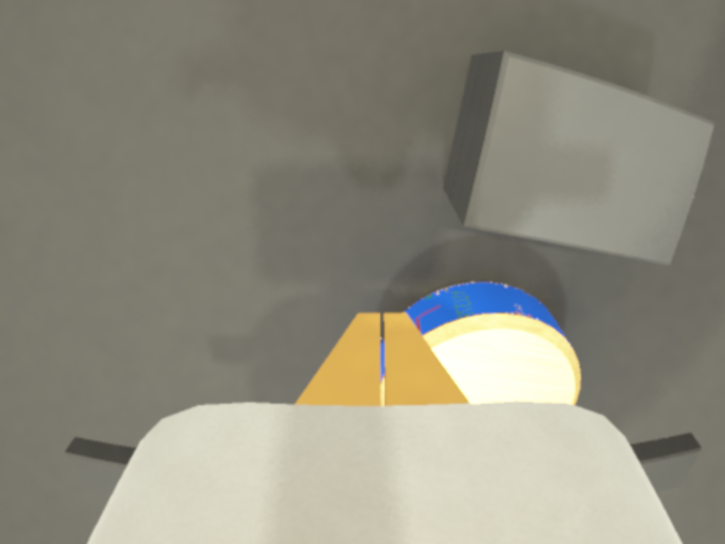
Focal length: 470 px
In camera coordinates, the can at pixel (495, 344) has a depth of 16.4 centimeters.
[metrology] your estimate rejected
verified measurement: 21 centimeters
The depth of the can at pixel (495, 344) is 21 centimeters.
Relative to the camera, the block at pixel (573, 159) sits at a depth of 15.7 centimeters.
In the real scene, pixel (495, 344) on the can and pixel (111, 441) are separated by 29.4 centimeters, point to point.
